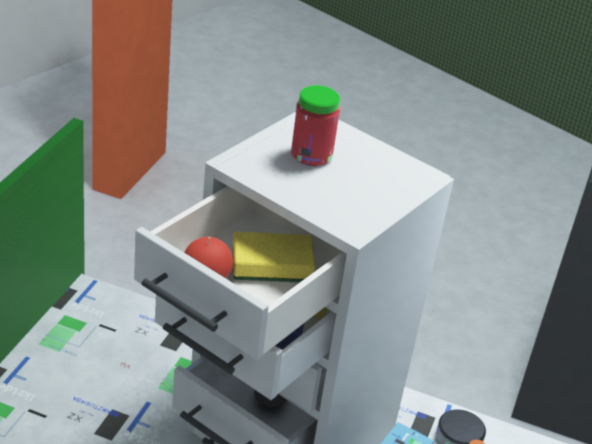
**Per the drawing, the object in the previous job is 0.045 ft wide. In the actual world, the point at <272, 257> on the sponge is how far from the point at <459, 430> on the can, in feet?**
roughly 1.9 ft

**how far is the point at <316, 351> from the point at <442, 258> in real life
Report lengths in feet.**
roughly 7.7 ft

